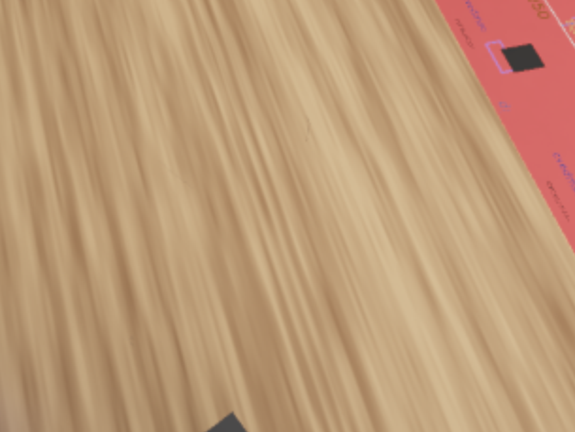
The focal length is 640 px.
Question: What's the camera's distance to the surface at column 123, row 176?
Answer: It's roughly 0.26 m from the lens.

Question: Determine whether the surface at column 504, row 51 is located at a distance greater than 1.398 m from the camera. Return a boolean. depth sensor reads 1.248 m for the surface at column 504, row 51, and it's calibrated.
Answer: False

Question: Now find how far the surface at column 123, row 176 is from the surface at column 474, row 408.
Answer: 0.163 m

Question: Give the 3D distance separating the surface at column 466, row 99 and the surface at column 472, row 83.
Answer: 0.01 m

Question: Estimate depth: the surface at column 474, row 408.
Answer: The camera is 0.242 m from the surface at column 474, row 408.

